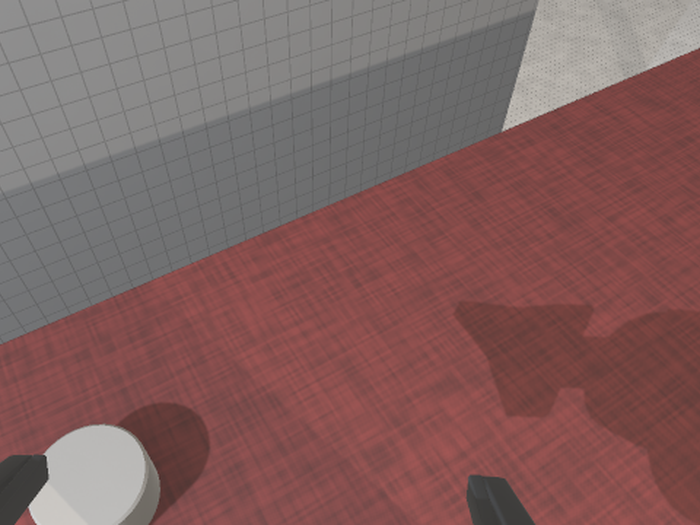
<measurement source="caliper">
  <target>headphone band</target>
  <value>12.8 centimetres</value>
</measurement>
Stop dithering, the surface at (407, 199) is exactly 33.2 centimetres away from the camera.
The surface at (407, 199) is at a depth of 33.2 centimetres.
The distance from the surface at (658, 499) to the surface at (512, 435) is 5.6 centimetres.
